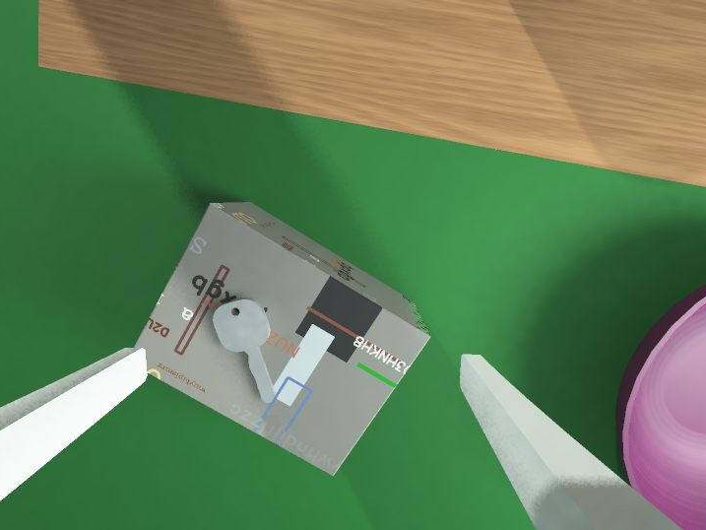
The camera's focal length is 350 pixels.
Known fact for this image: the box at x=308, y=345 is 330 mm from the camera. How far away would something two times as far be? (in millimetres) 660 mm.
